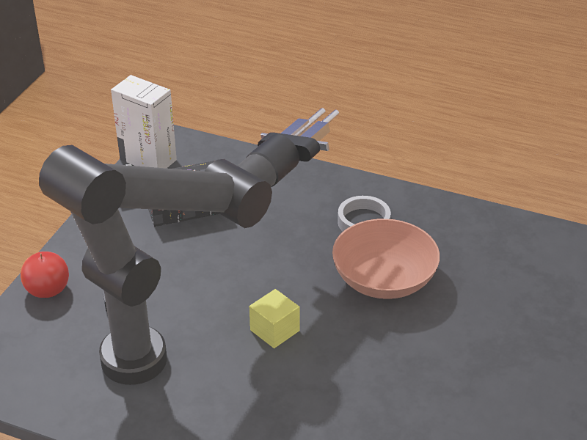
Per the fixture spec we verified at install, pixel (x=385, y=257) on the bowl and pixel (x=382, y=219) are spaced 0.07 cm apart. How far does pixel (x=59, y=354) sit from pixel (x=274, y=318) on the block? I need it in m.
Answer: Around 0.35 m.
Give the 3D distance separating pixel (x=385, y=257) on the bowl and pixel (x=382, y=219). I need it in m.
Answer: It looks closer to 0.07 m, so I'd double-check that 0.07 cm.
